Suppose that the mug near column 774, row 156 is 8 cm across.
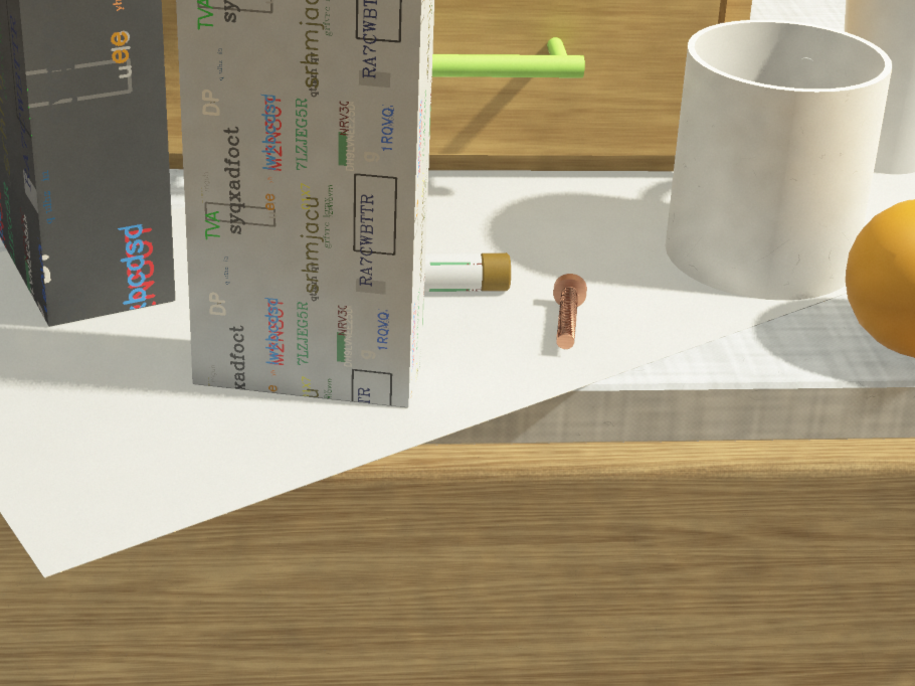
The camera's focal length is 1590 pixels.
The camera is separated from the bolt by 64 cm.
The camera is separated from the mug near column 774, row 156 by 63 cm.
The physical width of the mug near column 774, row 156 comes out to 8 cm.
